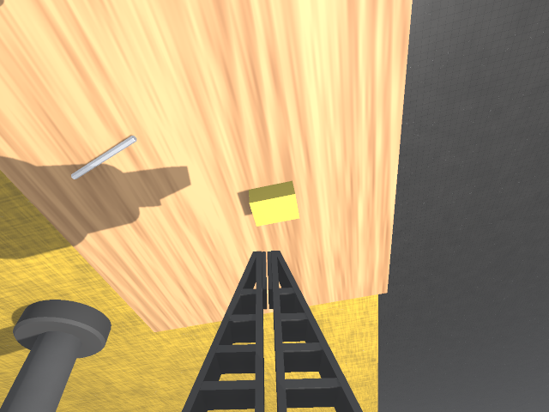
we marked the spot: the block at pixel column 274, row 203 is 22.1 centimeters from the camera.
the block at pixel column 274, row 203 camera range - 22.1 centimeters
